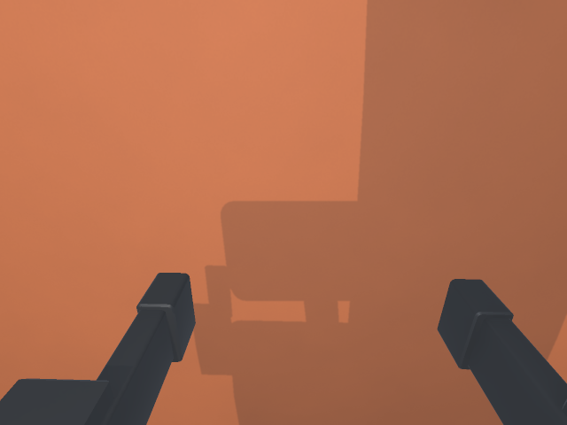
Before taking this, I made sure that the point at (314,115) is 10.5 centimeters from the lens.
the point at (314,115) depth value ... 10.5 centimeters
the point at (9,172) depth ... 11.5 centimeters
